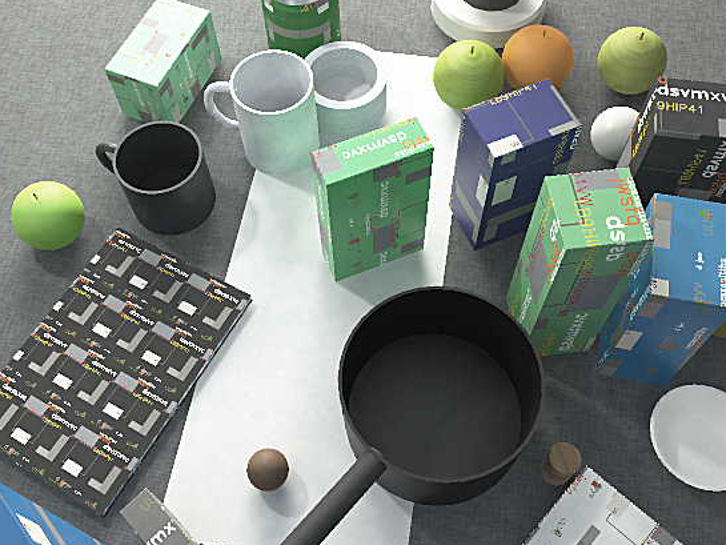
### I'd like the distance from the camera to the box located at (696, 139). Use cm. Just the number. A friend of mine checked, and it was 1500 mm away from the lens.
150

